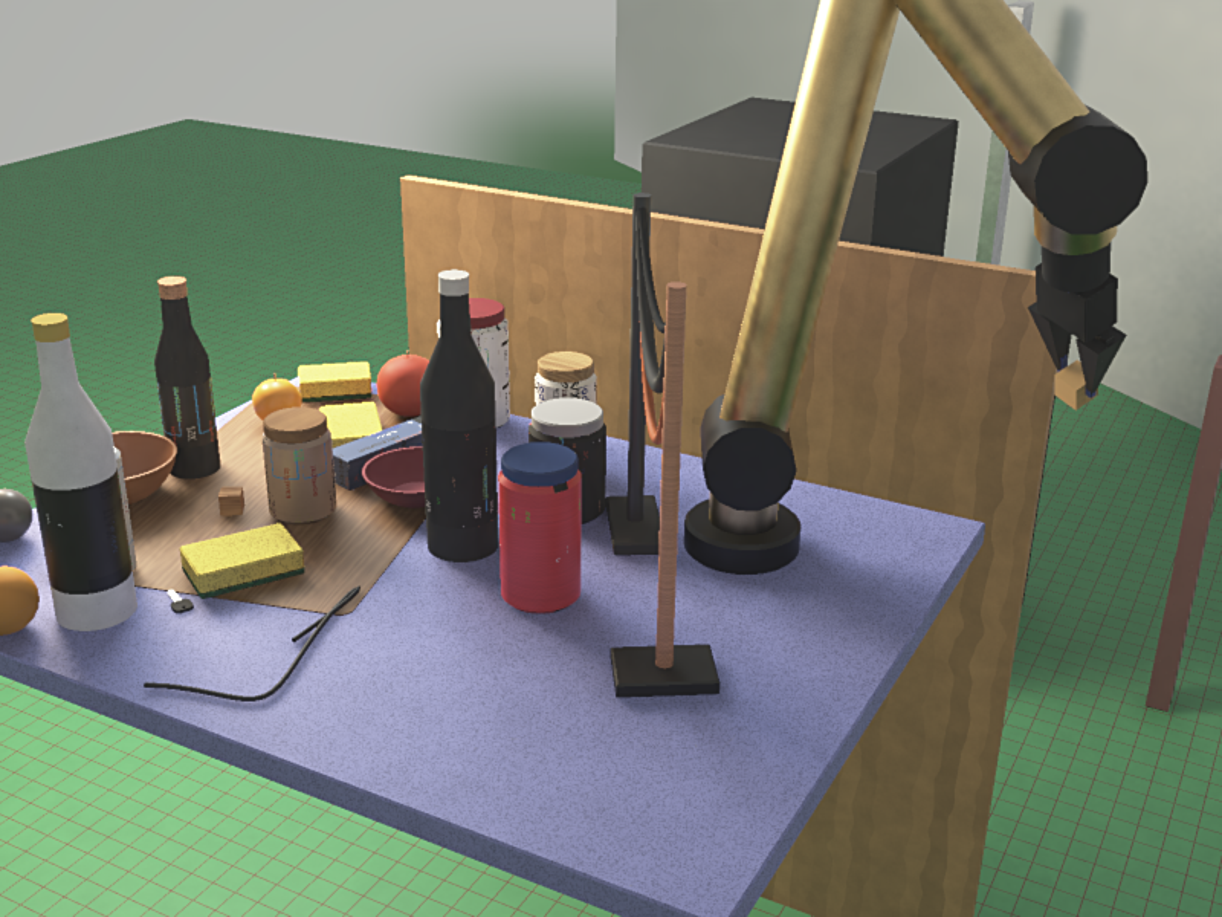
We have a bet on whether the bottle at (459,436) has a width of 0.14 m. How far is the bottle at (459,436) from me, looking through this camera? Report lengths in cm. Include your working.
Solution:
Actual size ≈ 7.2 cm
Endpoints: (422, 417), (494, 414)
Apparent size = √((494 - 422)² + (417 - 414)²) = 72 px
Focal length ≈ 1430 px
Depth = focal length × actual size / apparent size = 1430 × 7.2 / 72 = 143.0 cm
